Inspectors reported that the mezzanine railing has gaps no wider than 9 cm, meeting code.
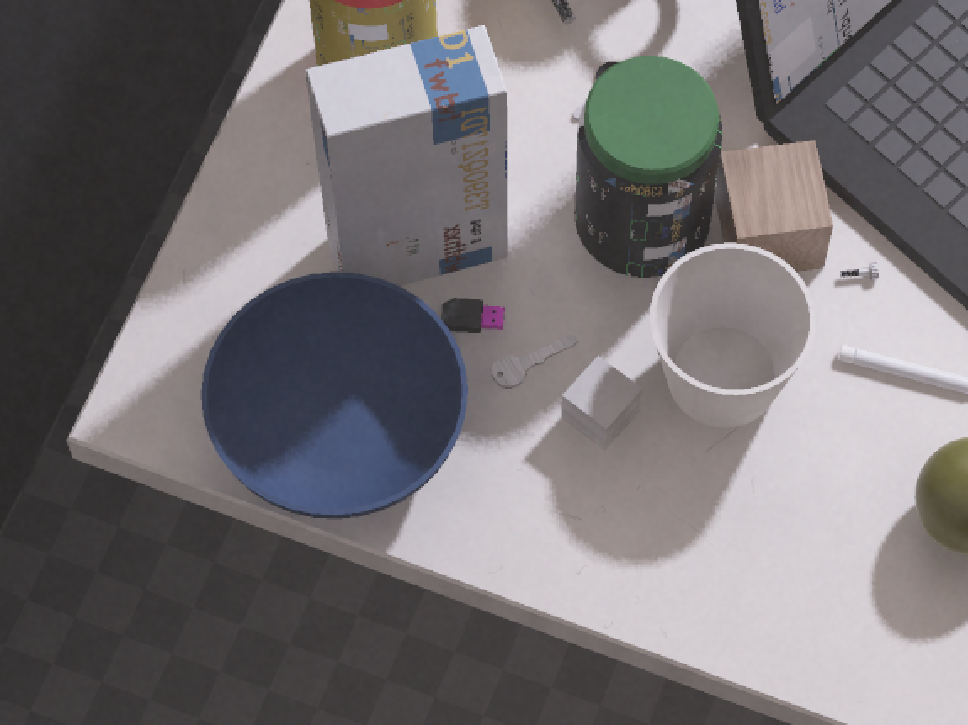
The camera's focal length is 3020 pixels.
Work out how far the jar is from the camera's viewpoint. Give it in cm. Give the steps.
True span: about 7.4 cm
Opposite edges: (576, 163), (717, 169)
Apparent span = sqrt((717 - 576)^2 + (169 - 163)^2) = 141 px
Depth = focal length * true span / apparent span = 3020 * 7.4 / 141 = 158.5 cm
